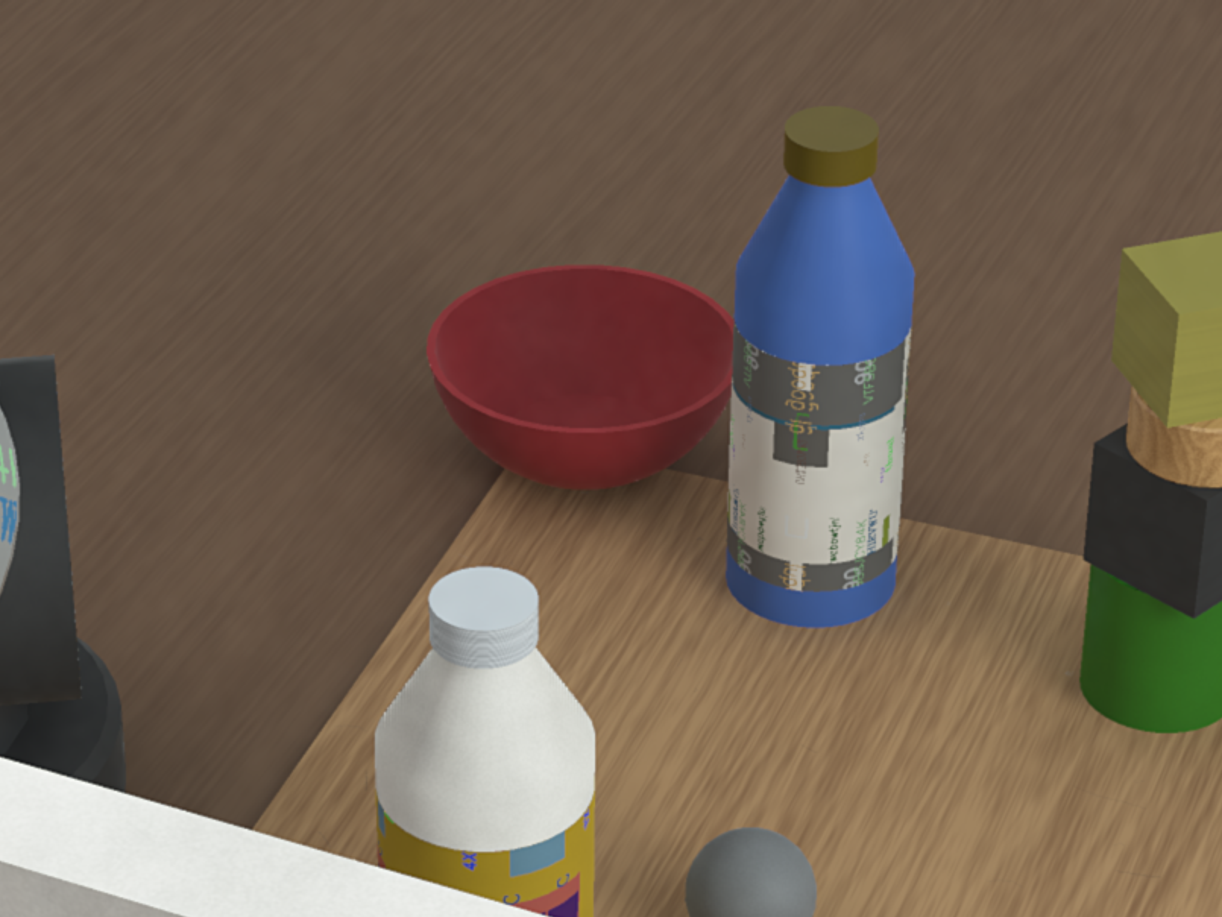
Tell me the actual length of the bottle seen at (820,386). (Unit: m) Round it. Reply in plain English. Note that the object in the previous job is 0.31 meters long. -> My estimate is 0.2 meters.
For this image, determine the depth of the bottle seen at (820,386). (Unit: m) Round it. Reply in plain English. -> Close to 1.3 meters.
